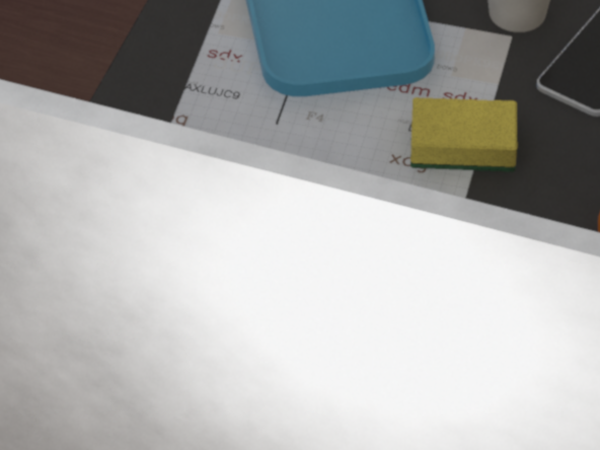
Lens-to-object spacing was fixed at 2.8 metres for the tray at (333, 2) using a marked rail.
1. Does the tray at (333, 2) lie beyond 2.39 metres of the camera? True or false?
true
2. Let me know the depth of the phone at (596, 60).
2.73 metres
